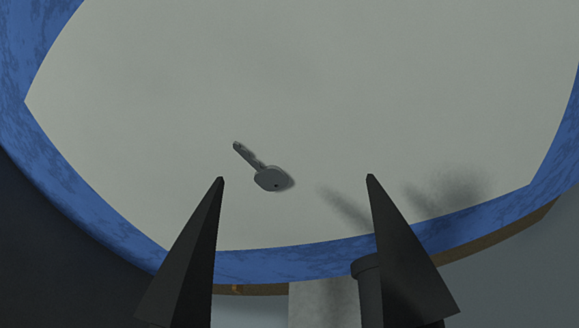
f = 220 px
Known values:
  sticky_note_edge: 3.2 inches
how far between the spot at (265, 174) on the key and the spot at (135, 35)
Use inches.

5.5

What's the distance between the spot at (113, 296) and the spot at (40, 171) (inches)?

13.7

